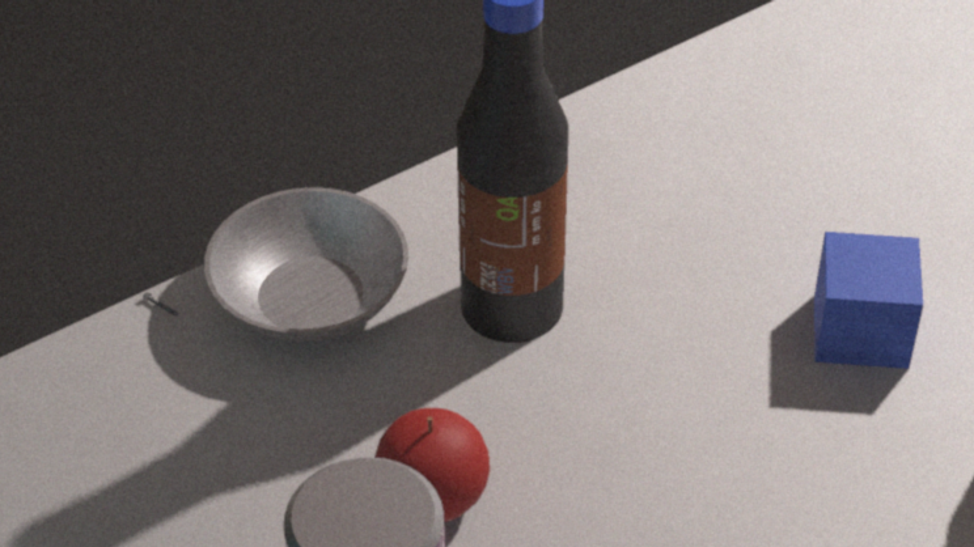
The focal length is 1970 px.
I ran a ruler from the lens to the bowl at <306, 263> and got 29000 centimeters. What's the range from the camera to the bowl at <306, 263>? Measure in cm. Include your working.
29000 centimeters can't be right, so I'll go by the picture.
Actual size: about 11.5 cm
Endpoints: (204, 264), (406, 264)
Apparent size = 406 - 204 = 202 px
Distance from the camera = focal length * actual size / apparent size = 1970 * 11.5 / 202 = 112.2 cm
